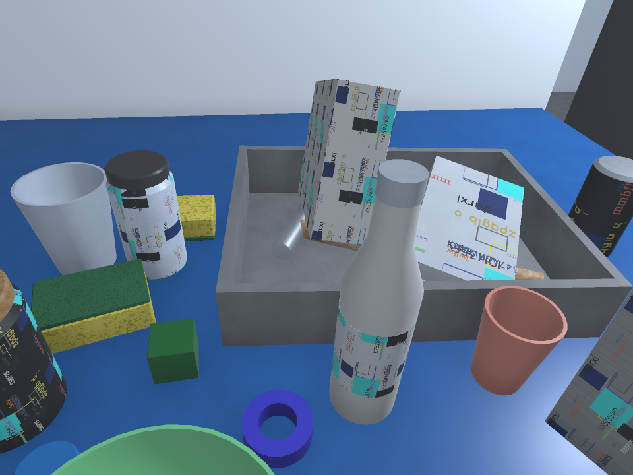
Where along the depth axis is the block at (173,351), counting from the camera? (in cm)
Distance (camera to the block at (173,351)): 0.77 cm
It looks closer to 38.2 cm, so I'd double-check that 0.77 cm.
